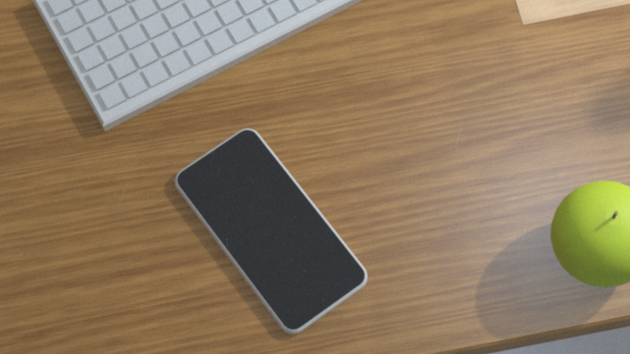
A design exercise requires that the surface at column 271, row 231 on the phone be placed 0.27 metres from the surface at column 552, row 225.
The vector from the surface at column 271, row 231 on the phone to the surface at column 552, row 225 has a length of 0.209 metres.
